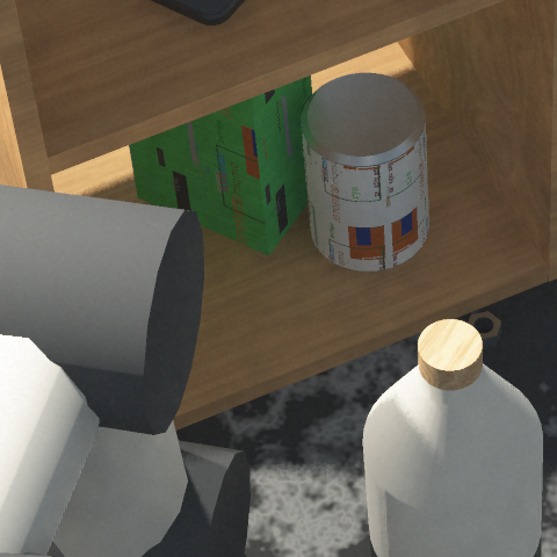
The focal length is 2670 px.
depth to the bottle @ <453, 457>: 4.2 ft
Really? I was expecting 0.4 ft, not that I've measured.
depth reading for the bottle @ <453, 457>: 4.2 ft
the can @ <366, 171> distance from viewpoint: 5.2 ft
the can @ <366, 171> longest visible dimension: 0.4 ft
